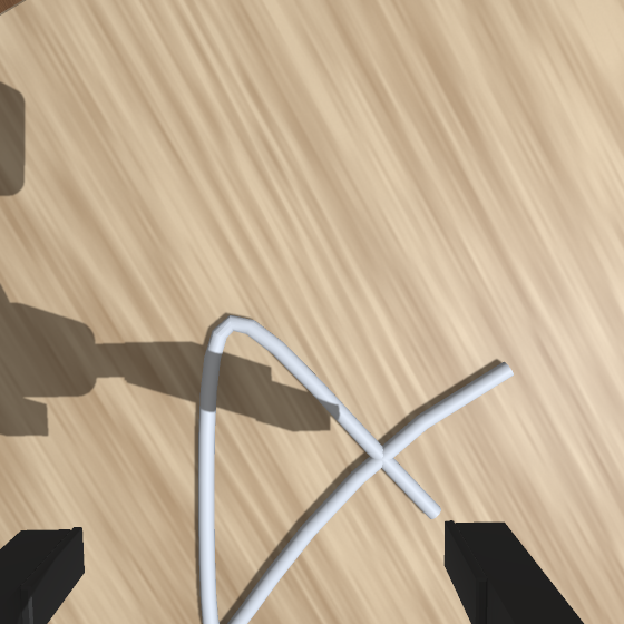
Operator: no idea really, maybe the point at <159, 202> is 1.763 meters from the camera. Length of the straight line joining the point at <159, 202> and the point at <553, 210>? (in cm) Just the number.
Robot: 14.1
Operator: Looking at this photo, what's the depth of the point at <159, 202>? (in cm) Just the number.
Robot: 19.1
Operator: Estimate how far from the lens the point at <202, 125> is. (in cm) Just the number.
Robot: 18.9
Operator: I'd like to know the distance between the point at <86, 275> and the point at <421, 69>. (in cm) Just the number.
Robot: 14
